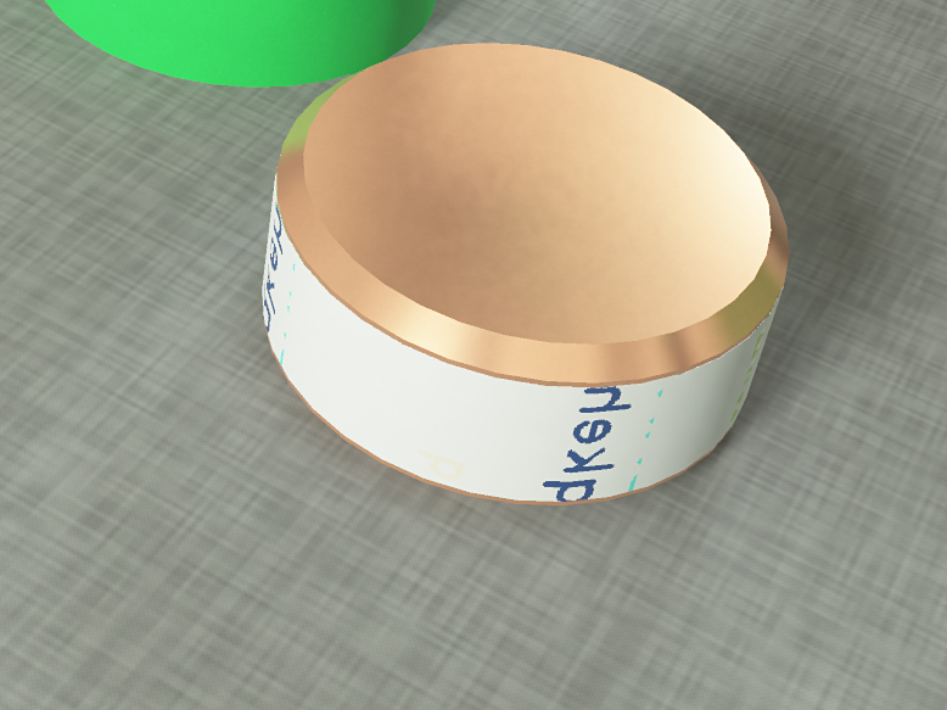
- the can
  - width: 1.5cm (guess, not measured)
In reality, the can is 8.1cm wide.
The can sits 29.7cm from the camera.
